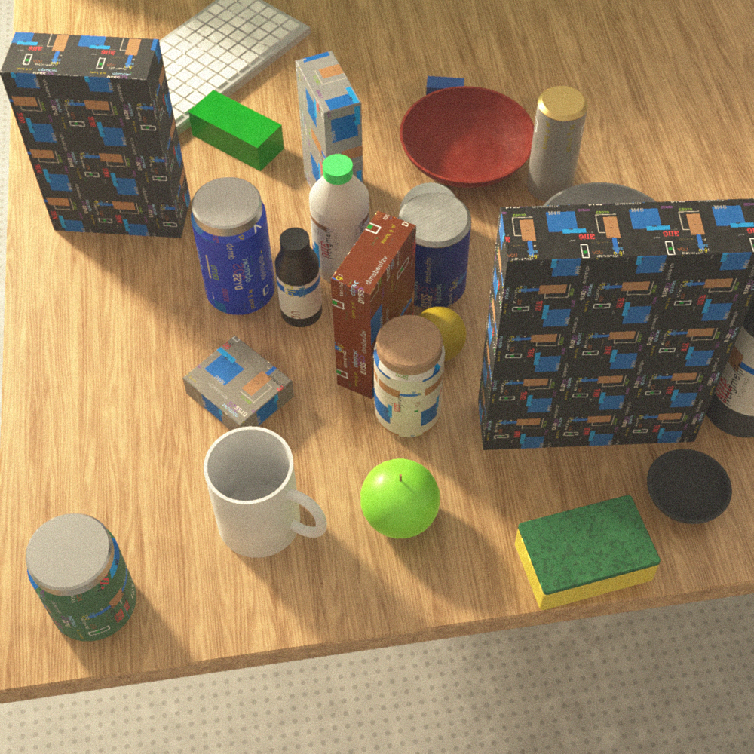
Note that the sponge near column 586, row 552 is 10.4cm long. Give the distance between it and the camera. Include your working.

Actual size: about 10.4 cm (as stated)
Edge pixels: (524, 568), (649, 534)
Size in the image = sqrt((649 - 524)^2 + (568 - 534)^2) = 130 px
Focal length: about 1200 px
Depth = focal length * actual size / size in the image = 1200 * 10.4 / 130 = 96.0 cm
